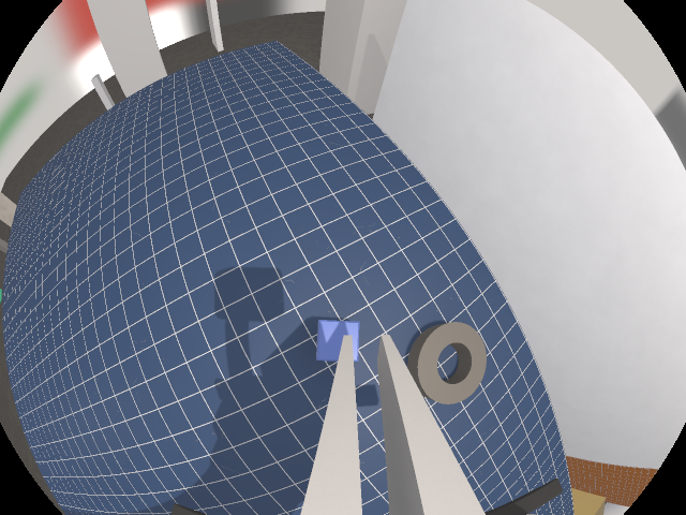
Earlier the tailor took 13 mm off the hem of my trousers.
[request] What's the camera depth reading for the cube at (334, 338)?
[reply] About 141 mm.
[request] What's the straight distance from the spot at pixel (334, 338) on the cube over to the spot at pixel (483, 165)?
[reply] About 556 mm.
